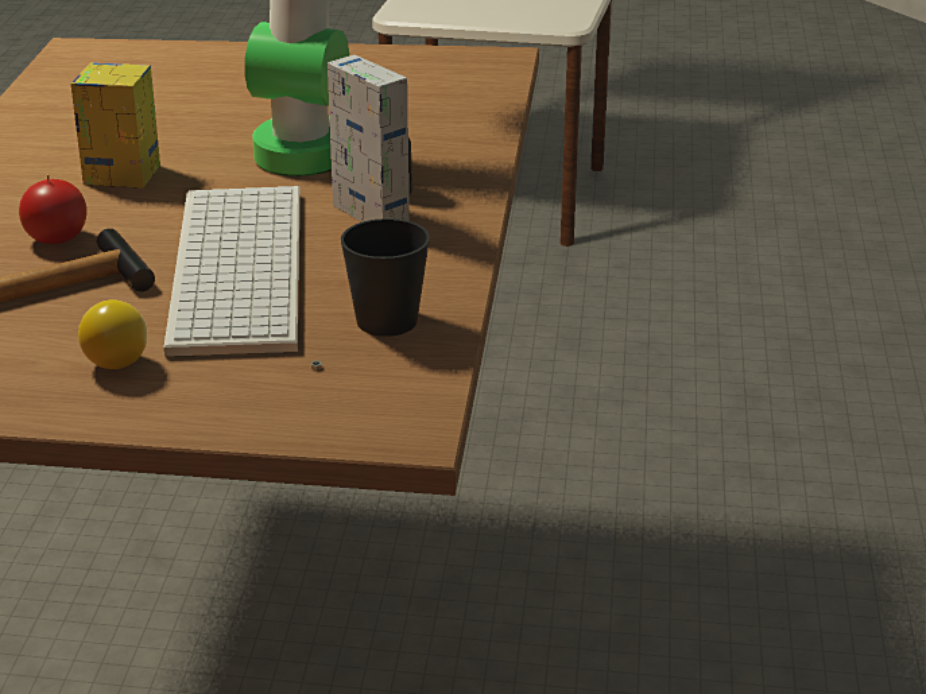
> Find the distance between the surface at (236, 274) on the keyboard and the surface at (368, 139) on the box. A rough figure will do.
0.2 meters.
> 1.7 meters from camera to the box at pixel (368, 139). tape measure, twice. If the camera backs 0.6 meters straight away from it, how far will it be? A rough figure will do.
2.3 meters.
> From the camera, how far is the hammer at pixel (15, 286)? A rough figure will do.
1.6 meters.
